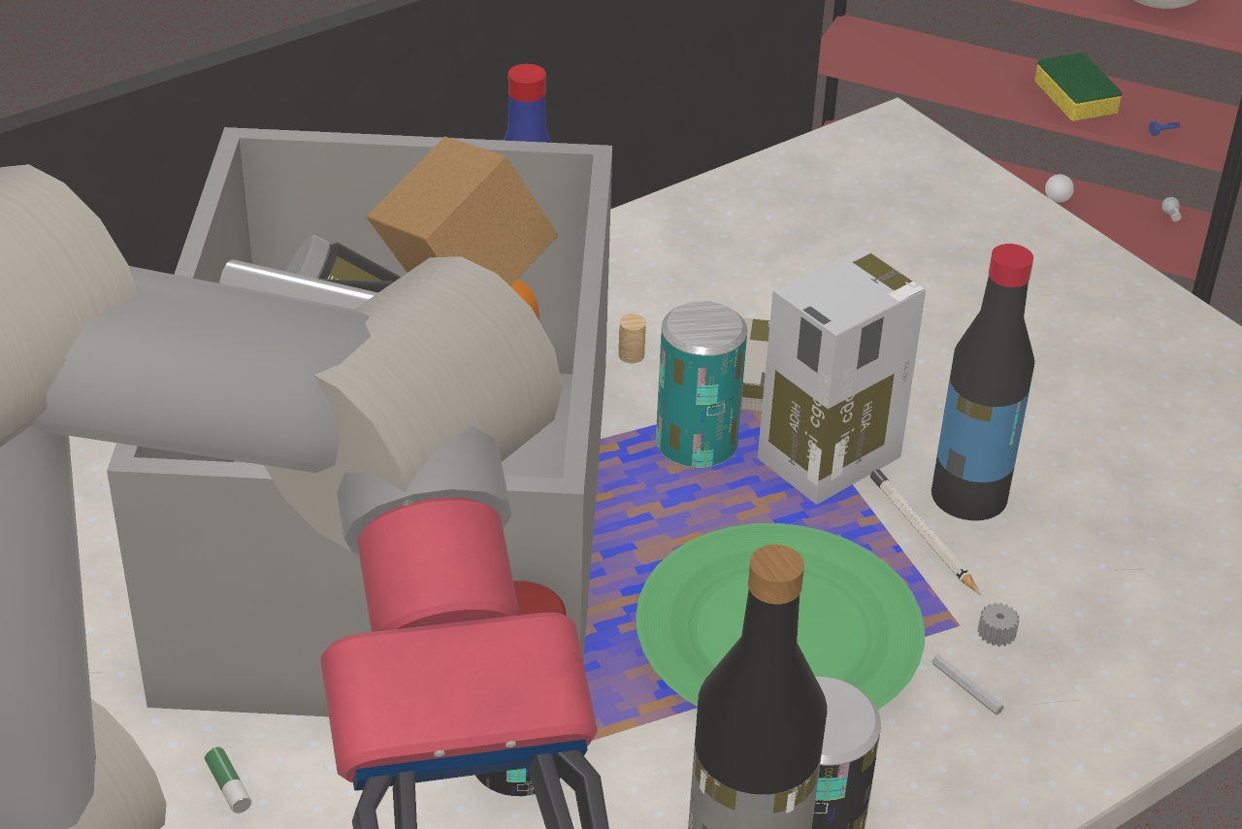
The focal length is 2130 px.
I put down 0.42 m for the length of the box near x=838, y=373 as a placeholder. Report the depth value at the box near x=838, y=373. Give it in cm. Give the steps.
Actual span: about 19.8 cm
Endpoints: (817, 503), (855, 250)
Span in pixels = sqrt((855 - 817)^2 + (503 - 250)^2) = 256 px
Depth = focal length * actual span / span in pixels = 2130 * 19.8 / 256 = 164.7 cm
